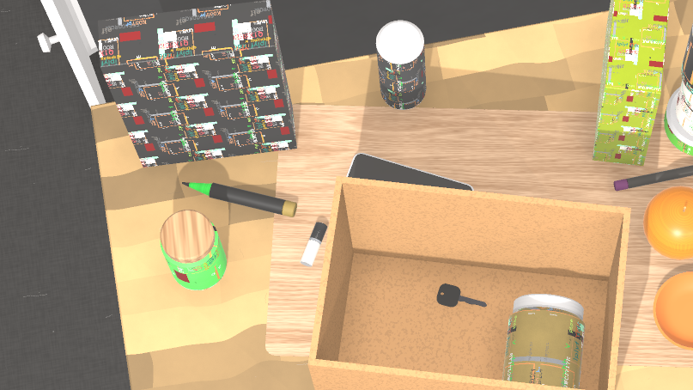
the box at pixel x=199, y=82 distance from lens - 1.95 metres
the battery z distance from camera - 2.09 metres
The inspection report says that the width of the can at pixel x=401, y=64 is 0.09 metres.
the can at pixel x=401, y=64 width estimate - 0.09 metres
